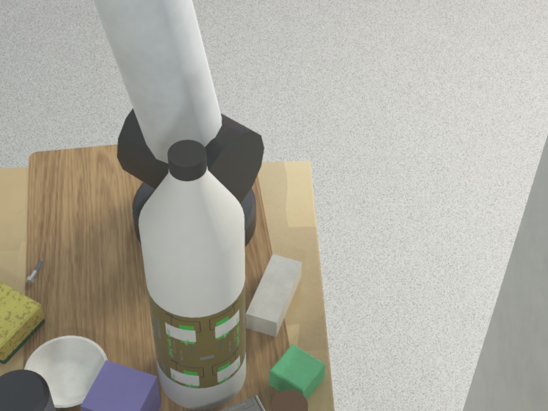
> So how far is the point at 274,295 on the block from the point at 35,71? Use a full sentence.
Taking depth into account, the point at 274,295 on the block and the point at 35,71 are 60.4 in apart.
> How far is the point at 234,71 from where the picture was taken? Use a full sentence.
The distance between the lens and the point at 234,71 is 94.2 in.
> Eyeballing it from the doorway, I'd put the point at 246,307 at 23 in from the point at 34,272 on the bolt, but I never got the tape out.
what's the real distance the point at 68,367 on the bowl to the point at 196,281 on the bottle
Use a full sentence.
The straight-line distance between the point at 68,367 on the bowl and the point at 196,281 on the bottle is 9.8 in.
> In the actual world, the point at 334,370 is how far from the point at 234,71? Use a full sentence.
Measured in 3D, the distance from the point at 334,370 to the point at 234,71 is 34.4 in.
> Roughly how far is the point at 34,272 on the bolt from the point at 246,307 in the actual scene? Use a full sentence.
The direct distance between the point at 34,272 on the bolt and the point at 246,307 works out to 9.2 in.
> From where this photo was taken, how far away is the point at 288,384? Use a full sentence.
In camera coordinates, the point at 288,384 has a depth of 37.6 in.
